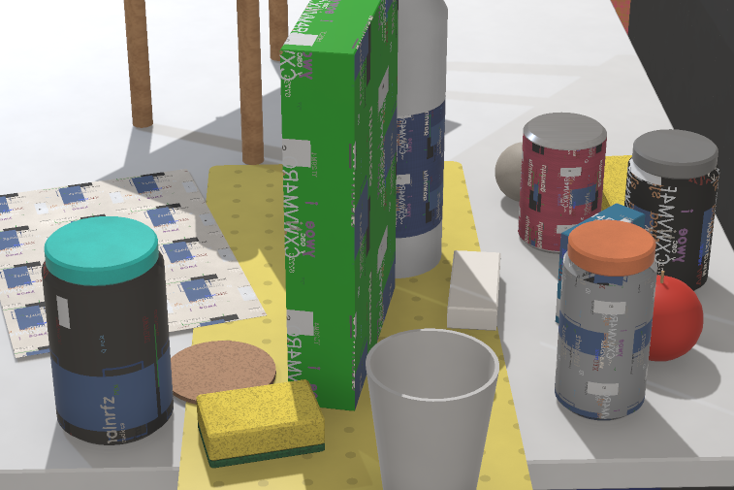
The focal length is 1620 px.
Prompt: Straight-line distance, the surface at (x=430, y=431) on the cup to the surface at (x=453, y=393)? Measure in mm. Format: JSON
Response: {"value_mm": 79}

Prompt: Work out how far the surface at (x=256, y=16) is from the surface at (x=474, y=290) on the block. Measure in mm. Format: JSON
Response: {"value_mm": 373}

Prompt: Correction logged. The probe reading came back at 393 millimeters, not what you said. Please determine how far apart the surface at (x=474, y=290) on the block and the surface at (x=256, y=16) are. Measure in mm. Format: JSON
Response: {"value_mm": 393}

